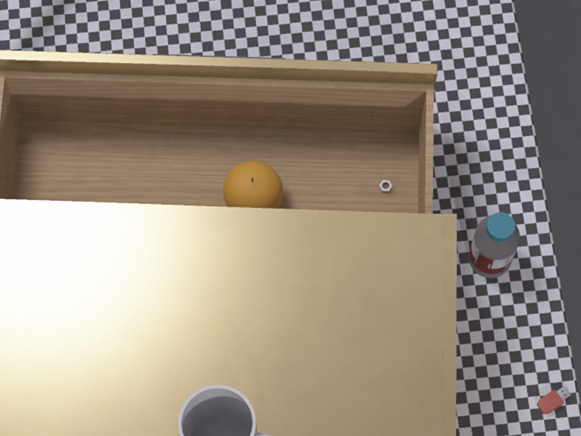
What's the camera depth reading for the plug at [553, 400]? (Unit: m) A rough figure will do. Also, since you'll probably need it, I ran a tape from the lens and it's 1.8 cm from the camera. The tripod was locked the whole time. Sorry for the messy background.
I think there's been a mix-up: it looks like 1.8 m, not 1.8 cm.
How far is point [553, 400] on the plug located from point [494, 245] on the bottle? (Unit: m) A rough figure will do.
0.2 m
